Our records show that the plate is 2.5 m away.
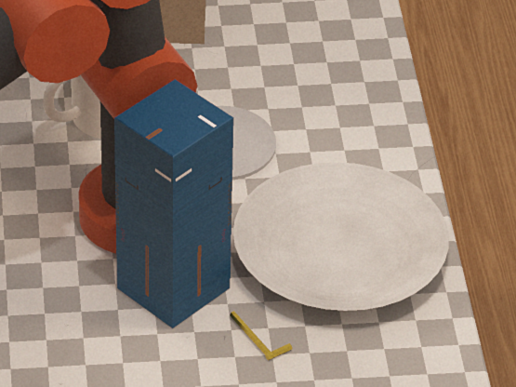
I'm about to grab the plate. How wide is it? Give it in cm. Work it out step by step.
Distance ≈ 250.0 cm, as given
Opposite edges: (233, 236), (448, 236)
Span in the image = 448 − 233 = 215 px
Focal length ≈ 2700 px
Real span = distance × span in the image / focal length = 250.0 × 215 / 2700 = 19.9 cm
